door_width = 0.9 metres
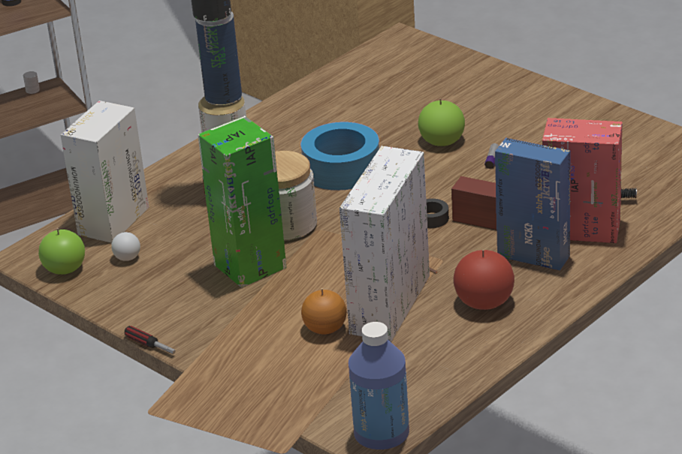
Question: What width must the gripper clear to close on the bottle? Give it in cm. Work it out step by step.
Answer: Depth: about 226.7 cm
Endpoints: (350, 387), (407, 383)
Size in pixels = sqrt((407 - 350)^2 + (387 - 383)^2) = 57 px
Focal length: about 1910 px
Real size = depth * size in pixels / focal length = 226.7 * 57 / 1910 = 6.8 cm
